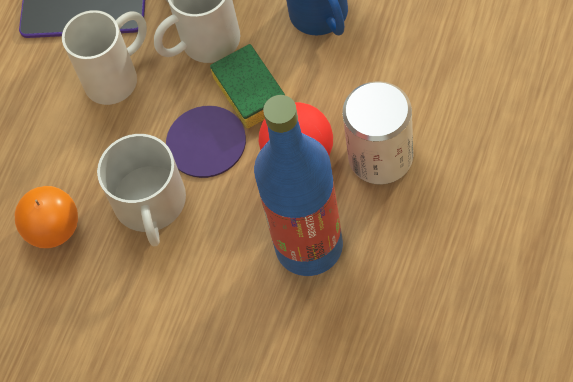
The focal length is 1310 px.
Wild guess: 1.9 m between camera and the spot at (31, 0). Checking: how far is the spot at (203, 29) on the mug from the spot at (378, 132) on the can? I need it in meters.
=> 0.26 m
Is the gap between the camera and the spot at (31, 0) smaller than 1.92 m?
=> yes
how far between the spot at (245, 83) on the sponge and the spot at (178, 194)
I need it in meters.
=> 0.16 m
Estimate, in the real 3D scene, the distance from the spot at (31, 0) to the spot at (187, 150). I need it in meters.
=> 0.3 m
